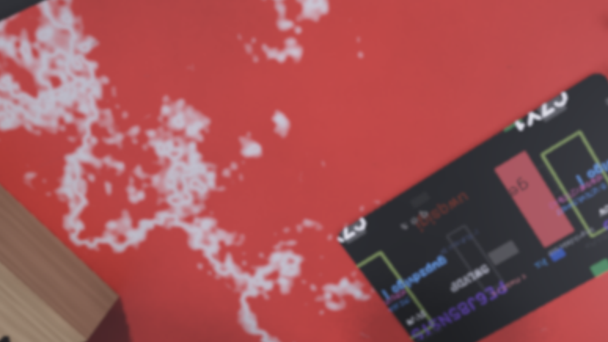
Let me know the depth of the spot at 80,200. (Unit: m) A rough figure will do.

0.2

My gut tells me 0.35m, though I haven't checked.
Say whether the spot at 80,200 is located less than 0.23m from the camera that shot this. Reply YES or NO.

YES

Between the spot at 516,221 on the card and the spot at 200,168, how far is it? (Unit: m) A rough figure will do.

0.09

